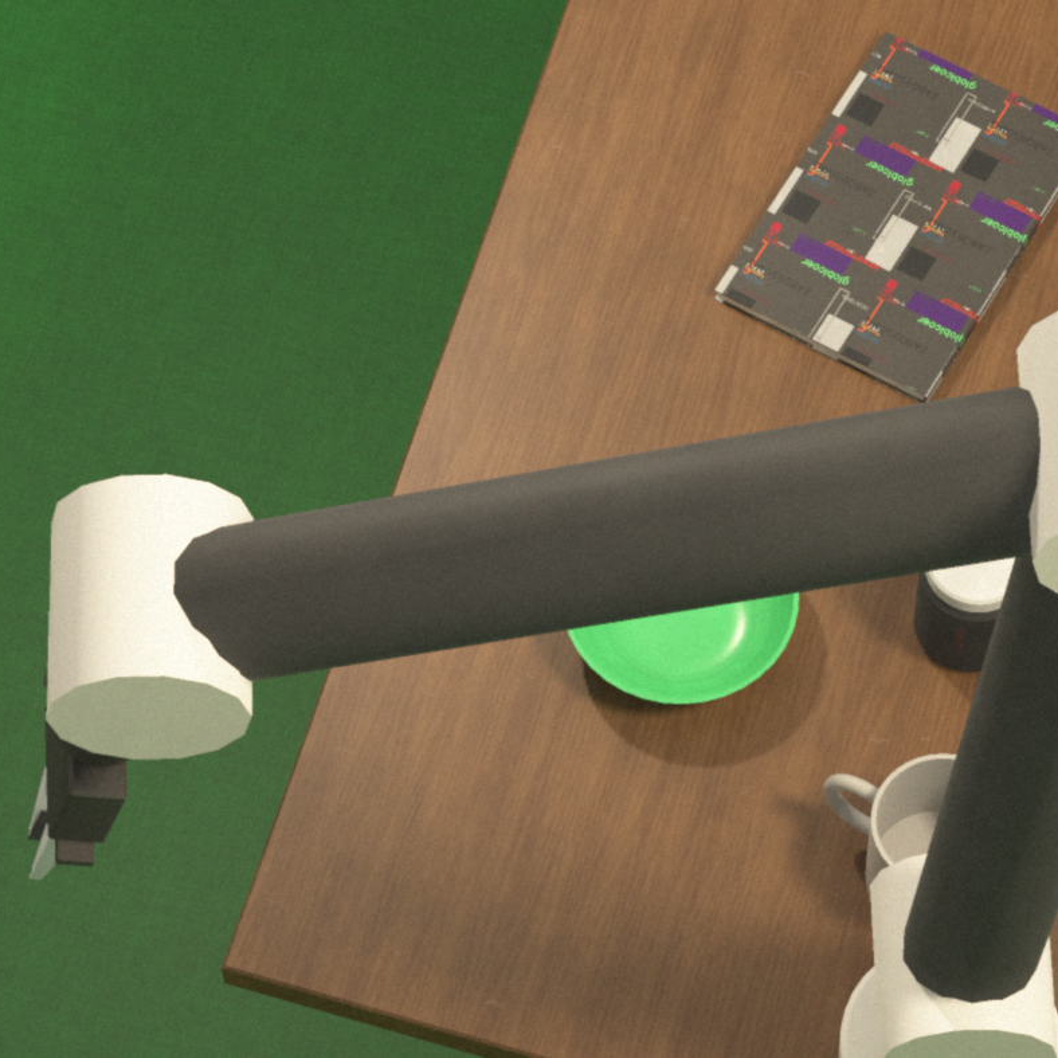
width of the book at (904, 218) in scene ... 0.16 metres.
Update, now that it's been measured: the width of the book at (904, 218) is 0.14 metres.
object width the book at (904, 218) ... 0.14 metres.
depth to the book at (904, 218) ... 2.83 metres.
